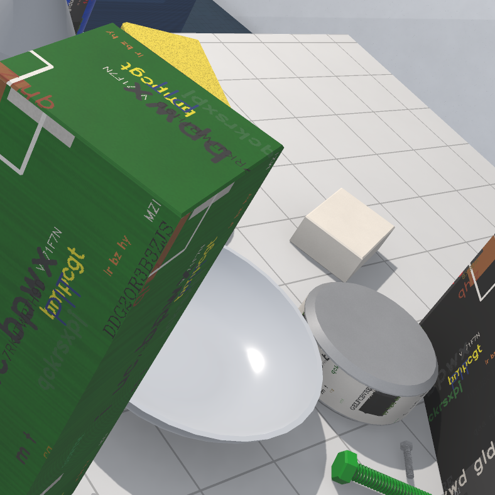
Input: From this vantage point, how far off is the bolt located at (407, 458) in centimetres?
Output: 52.5 cm
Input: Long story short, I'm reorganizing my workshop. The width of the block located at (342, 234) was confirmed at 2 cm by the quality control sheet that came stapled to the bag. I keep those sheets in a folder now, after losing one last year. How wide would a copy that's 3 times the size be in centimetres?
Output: 6 cm
